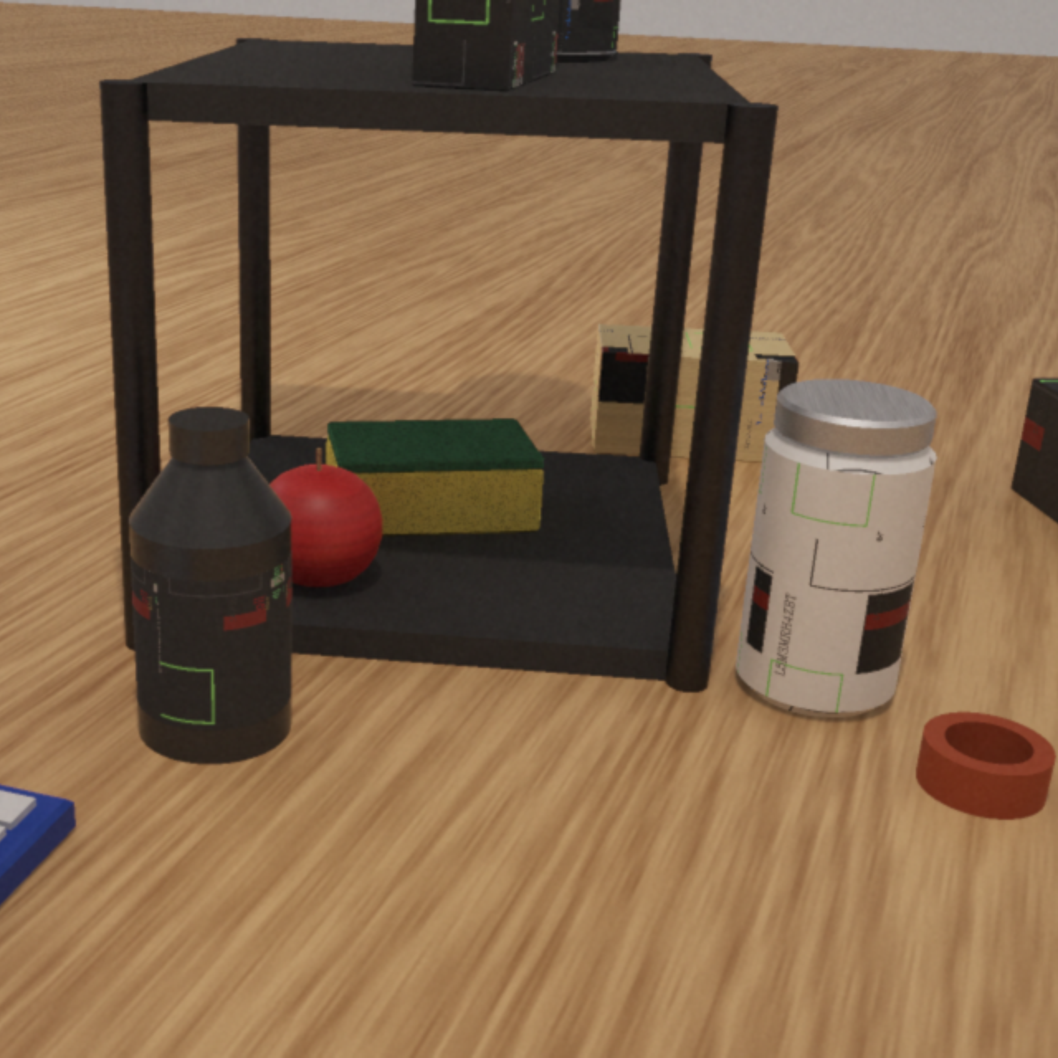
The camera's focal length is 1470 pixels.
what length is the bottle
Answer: 13.7 cm.
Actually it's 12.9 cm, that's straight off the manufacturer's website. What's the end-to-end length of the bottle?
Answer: 12.9 cm.
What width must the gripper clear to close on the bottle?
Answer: 5.6 cm.
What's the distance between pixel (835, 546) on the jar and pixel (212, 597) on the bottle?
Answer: 23.1 cm.
